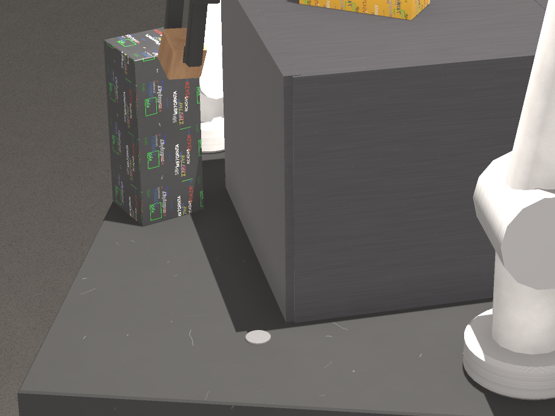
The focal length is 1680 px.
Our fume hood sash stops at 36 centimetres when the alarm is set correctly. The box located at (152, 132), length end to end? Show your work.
Depth: about 181.1 cm
Opposite edges: (149, 30), (160, 221)
Span in pixels = sqrt((160 - 149)^2 + (221 - 30)^2) = 191 px
Physical span = depth * span in pixels / focal length = 181.1 * 191 / 1680 = 20.6 cm
